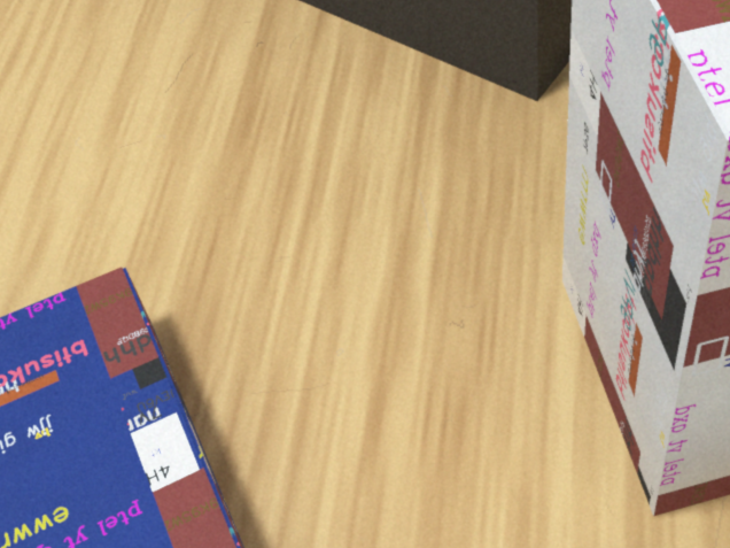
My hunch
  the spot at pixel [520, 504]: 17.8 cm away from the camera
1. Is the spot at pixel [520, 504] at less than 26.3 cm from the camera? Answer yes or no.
no
